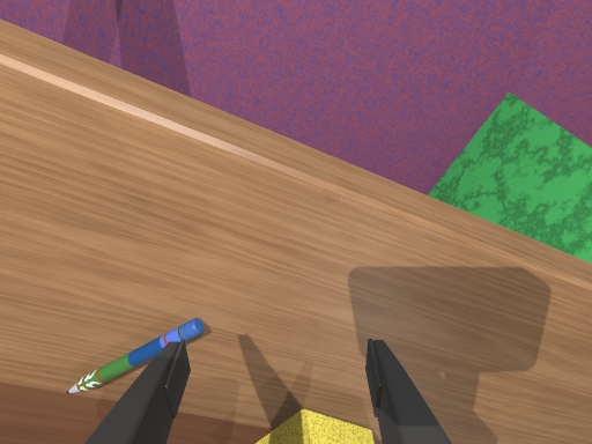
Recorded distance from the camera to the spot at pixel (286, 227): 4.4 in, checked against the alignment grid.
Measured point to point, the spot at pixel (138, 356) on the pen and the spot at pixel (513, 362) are 6 in apart.
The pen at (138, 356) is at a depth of 5.5 in.
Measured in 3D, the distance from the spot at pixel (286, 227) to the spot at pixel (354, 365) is 3.1 in.
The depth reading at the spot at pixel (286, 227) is 4.4 in.
